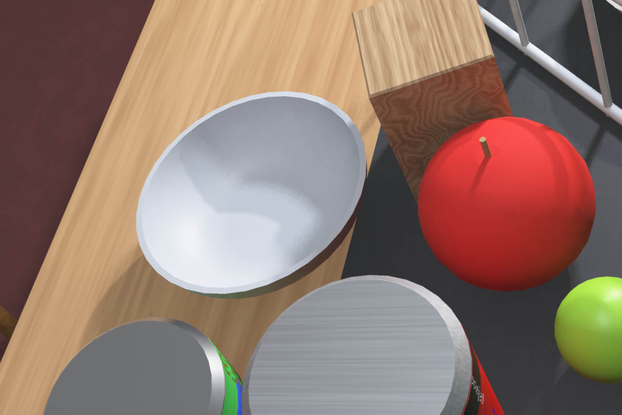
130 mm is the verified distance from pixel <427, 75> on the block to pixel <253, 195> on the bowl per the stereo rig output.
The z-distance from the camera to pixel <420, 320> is 334 mm.
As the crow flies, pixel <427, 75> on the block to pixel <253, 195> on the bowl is 130 mm.
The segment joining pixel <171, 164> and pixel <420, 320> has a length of 225 mm.
